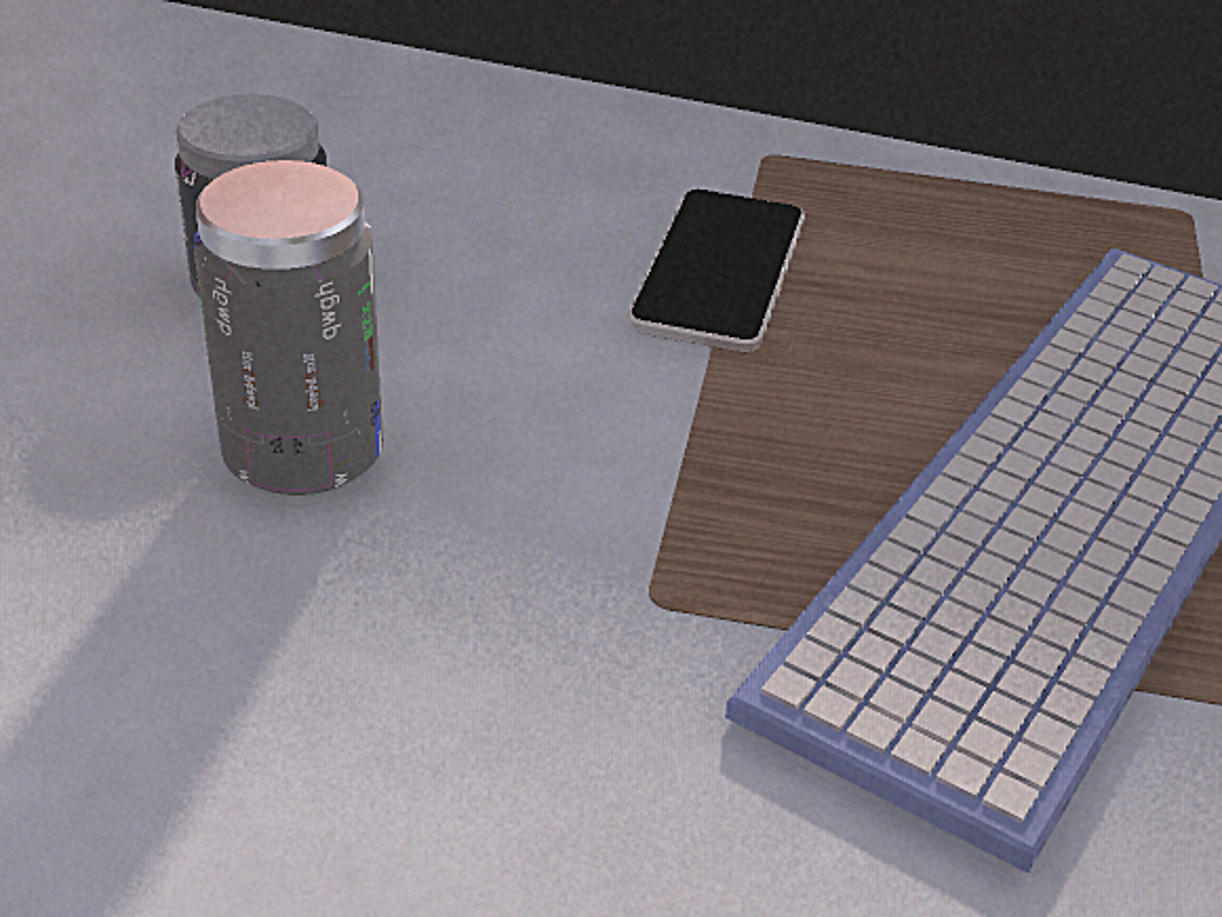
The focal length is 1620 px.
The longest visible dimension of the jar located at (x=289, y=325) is 15cm.
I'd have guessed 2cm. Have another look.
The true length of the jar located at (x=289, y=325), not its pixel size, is 15cm.
